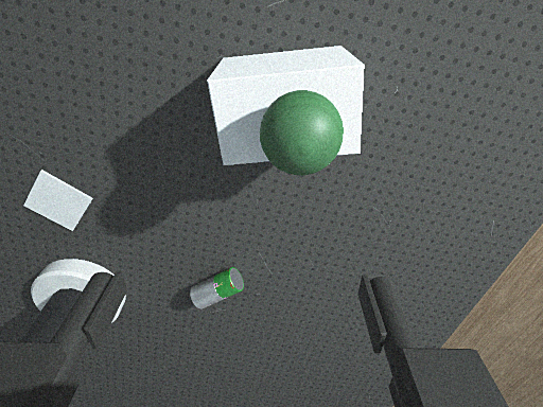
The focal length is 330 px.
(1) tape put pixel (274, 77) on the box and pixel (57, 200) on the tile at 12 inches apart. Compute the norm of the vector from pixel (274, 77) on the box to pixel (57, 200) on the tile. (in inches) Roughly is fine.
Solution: 12 inches
